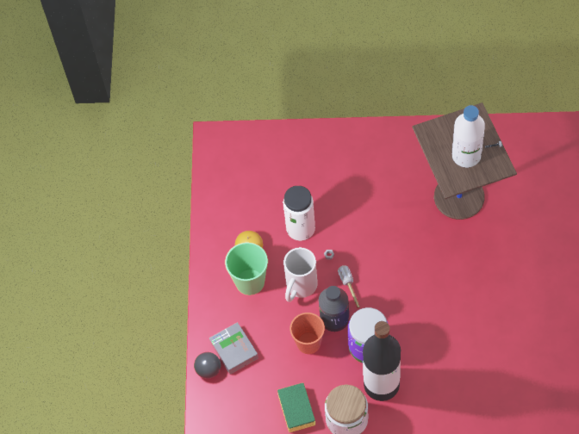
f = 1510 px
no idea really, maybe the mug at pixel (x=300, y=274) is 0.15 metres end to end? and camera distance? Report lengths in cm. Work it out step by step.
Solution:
Actual size ≈ 11.0 cm
Endpoints: (300, 248), (301, 297)
Size in the image = √((301 - 300)² + (297 - 248)²) = 49 px
Distance = focal length × actual size / size in the image = 1510 × 11.0 / 49 = 339.0 cm
